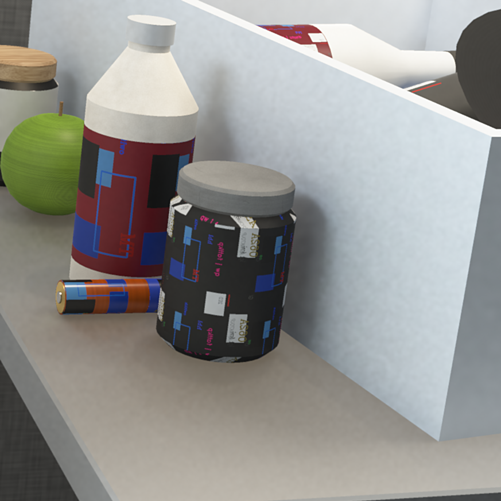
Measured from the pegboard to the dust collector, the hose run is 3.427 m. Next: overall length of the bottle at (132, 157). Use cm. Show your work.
Distance: about 101.5 cm
Endpoints: (124, 278), (151, 16)
Span in pixels = sqrt((151 - 124)^2 + (278 - 16)^2) = 263 px
Focal length: about 1640 px
Actual span = distance * span in pixels / focal length = 101.5 * 263 / 1640 = 16.3 cm
